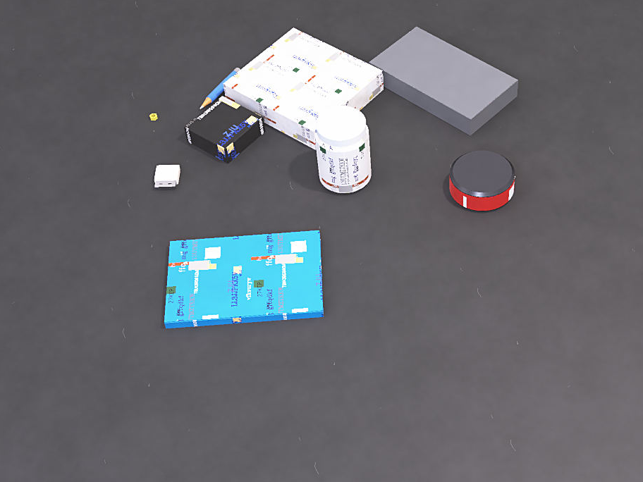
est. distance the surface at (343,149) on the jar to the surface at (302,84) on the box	20 cm.
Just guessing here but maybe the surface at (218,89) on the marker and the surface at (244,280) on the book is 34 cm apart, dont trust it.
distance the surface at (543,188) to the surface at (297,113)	35 cm.
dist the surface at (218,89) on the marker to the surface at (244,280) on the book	36 cm.
